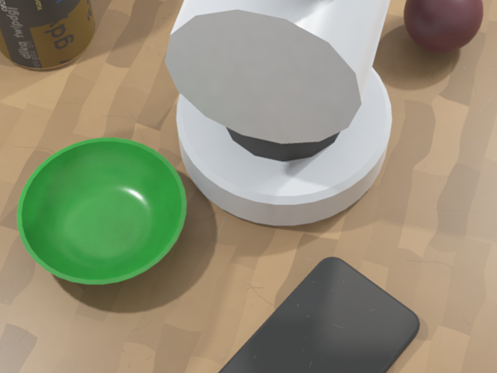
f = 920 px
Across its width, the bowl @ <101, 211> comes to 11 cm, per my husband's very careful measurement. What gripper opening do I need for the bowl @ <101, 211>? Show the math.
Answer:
Physical size = 11.0 cm (given)
So the width is 11.0 cm.
